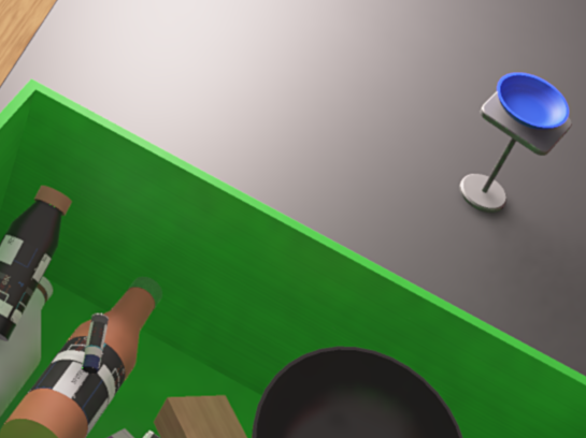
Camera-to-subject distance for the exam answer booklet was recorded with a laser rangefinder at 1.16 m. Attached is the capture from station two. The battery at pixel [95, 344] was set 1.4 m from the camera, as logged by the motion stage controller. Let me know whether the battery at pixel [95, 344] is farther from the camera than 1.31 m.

yes

